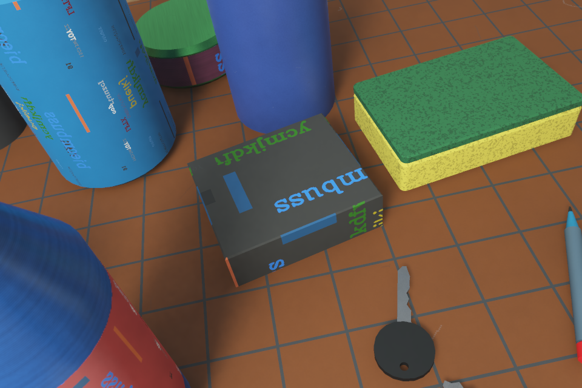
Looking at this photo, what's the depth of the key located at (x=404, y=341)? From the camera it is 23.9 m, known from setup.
It looks closer to 23.9 cm, so I'd double-check that 23.9 m.
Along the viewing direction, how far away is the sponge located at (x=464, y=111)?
About 29.6 cm.
